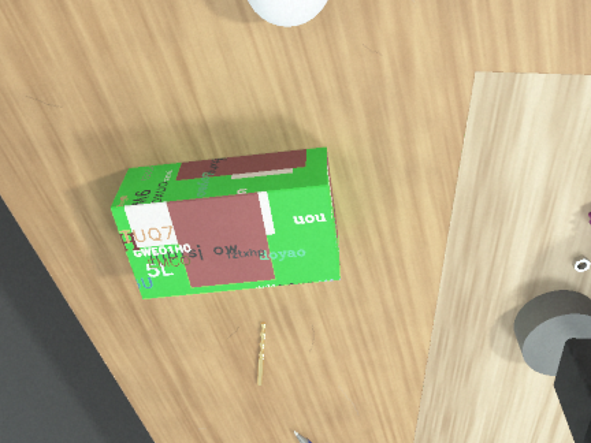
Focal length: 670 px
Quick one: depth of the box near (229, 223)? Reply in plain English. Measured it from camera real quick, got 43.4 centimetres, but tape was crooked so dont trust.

The camera sees the box near (229, 223) at a depth of 37.5 centimetres.

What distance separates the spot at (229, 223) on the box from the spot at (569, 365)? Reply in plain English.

From the spot at (229, 223) on the box to the spot at (569, 365) it is 27.7 centimetres.

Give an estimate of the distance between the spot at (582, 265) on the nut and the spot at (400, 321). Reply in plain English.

The Euclidean distance from the spot at (582, 265) on the nut to the spot at (400, 321) measures 12.9 centimetres.

